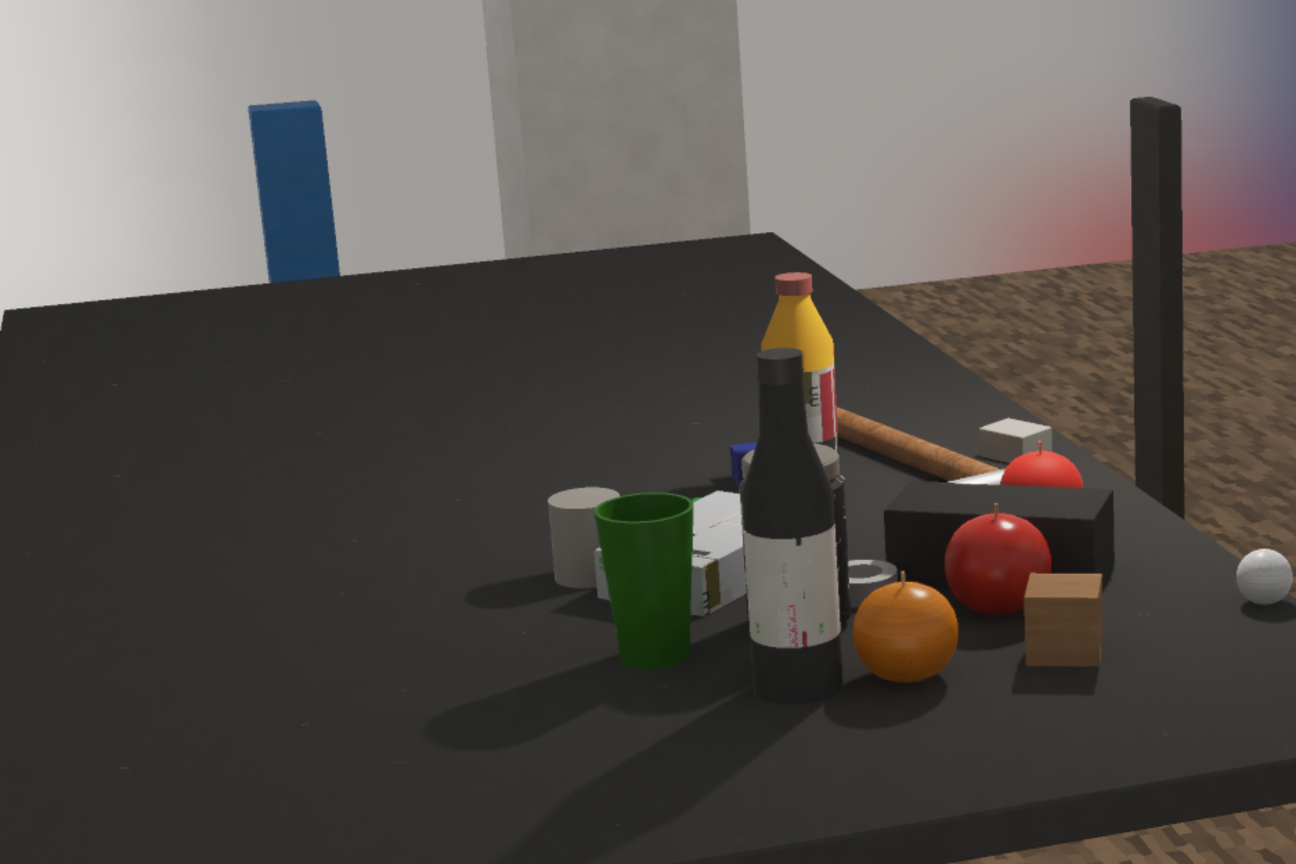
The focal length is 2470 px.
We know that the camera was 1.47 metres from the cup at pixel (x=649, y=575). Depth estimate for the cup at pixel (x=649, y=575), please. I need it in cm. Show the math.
Depth = 147.0 cm (your figure)
There's nothing to calculate: the depth is 147.0 cm.
